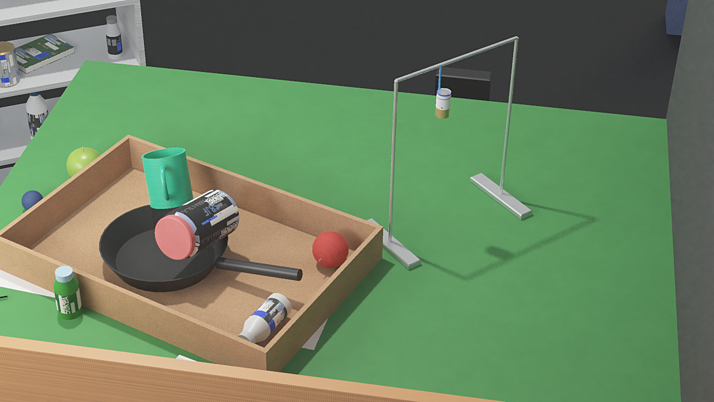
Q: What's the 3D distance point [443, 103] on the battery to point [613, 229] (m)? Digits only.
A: 0.47
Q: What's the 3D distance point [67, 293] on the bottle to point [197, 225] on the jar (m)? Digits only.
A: 0.26
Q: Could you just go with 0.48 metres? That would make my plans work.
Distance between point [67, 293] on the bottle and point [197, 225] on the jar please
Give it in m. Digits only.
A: 0.26
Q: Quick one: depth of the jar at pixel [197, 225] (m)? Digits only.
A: 2.27
